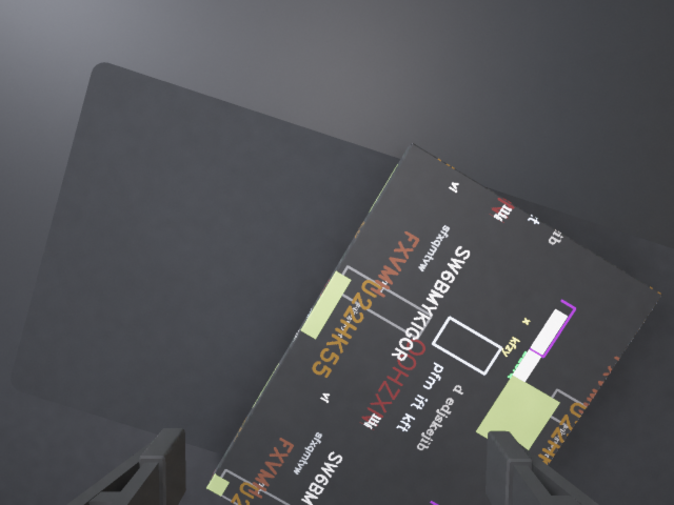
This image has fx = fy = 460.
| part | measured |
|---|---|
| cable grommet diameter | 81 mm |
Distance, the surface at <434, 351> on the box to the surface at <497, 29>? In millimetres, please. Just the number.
189
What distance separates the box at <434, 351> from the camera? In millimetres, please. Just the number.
262
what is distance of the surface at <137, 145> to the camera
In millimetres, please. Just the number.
272
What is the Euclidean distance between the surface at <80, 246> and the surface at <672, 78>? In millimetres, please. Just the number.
363
